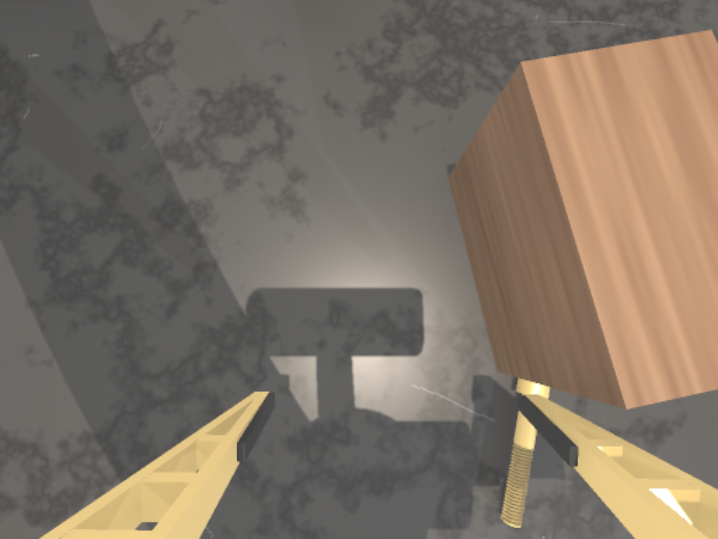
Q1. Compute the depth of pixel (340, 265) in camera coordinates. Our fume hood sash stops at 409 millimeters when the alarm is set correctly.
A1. about 165 millimeters

